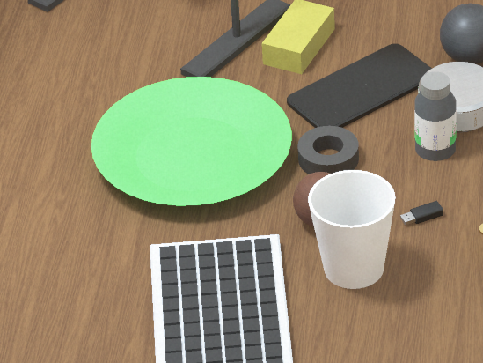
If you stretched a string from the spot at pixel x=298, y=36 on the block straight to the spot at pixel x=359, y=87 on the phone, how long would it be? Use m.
about 0.09 m
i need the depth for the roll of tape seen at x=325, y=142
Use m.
about 2.65 m
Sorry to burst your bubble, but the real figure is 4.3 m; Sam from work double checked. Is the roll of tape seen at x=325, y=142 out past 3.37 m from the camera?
yes
